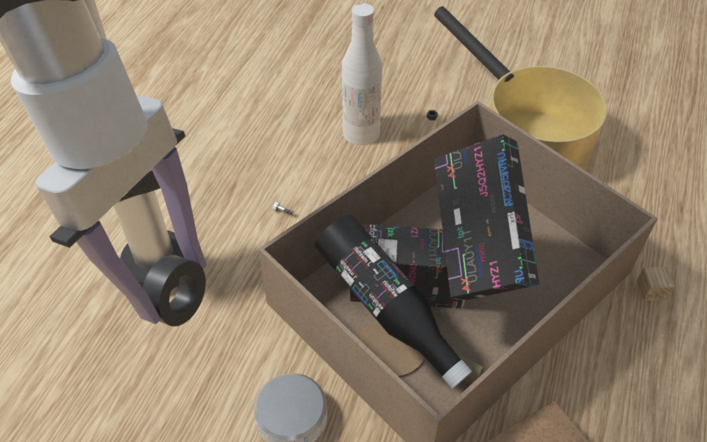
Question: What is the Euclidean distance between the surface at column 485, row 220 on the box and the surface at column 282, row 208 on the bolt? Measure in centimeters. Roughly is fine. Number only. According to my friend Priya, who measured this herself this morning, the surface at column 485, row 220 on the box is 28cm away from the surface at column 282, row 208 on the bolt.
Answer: 28

